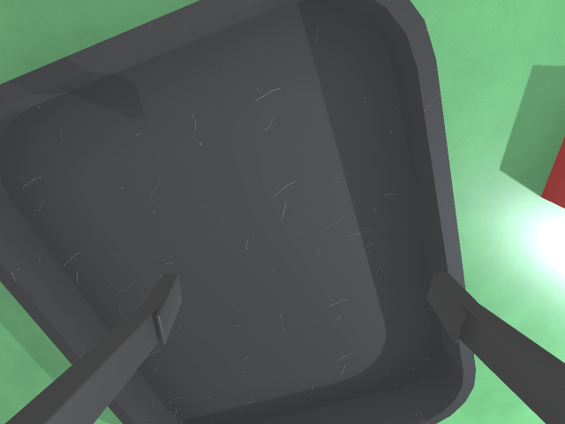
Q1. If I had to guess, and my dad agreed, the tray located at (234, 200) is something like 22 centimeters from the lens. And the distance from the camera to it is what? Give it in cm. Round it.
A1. 18

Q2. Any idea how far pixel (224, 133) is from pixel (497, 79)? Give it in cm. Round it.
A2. 14

